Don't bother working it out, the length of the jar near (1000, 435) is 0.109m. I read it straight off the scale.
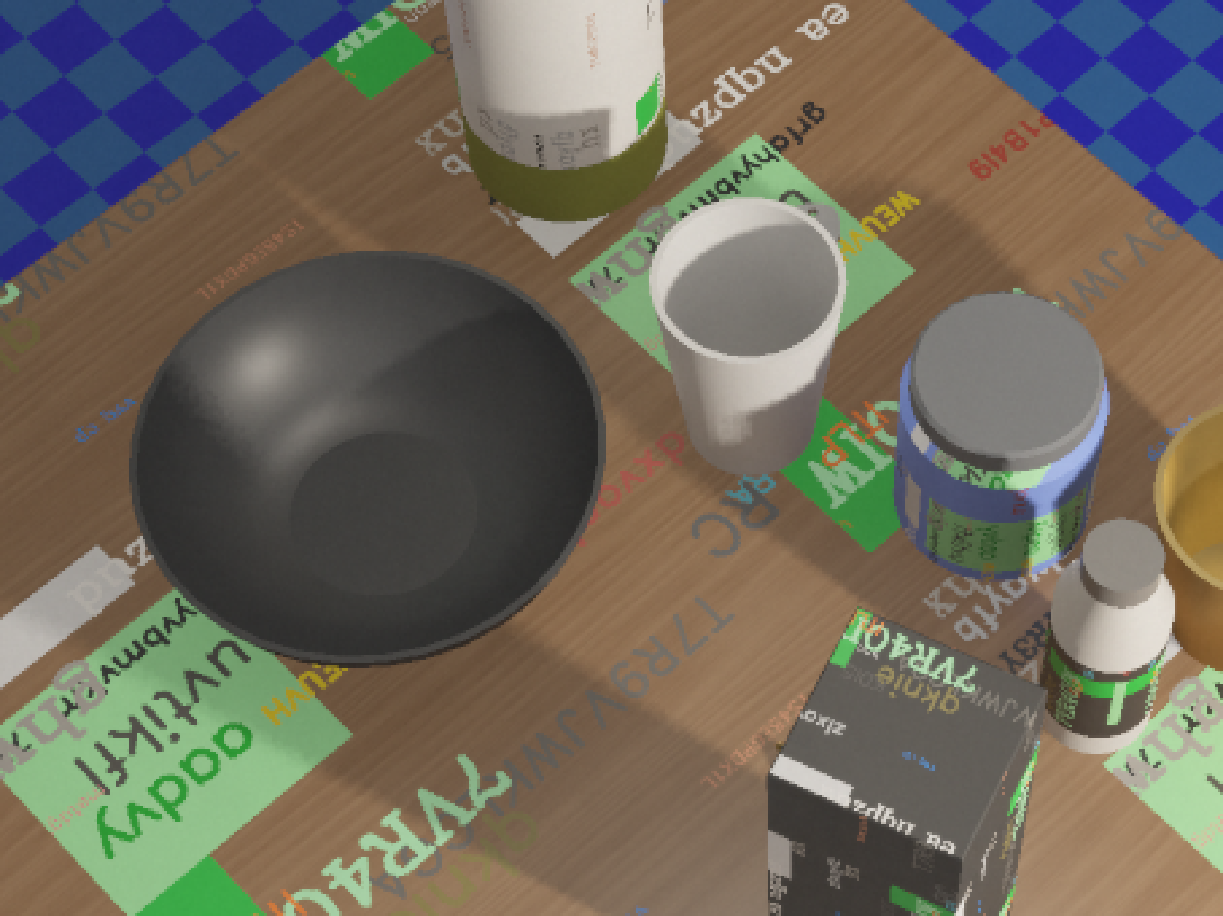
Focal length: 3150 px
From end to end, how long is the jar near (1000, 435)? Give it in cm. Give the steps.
Real size = 10.9 cm (your figure)
Answer: 10.9 cm
